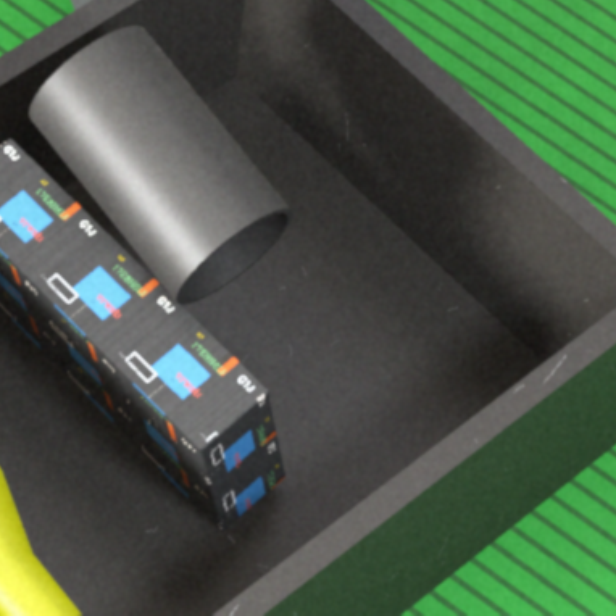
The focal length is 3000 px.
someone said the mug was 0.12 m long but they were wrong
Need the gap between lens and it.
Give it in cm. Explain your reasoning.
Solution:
Physical span ≈ 12.7 cm
Edges: (74, 57), (245, 269)
Span in pixels = sqrt((245 - 74)^2 + (269 - 57)^2) = 272 px
Distance = focal length * physical span / span in pixels = 3000 * 12.7 / 272 = 140.1 cm
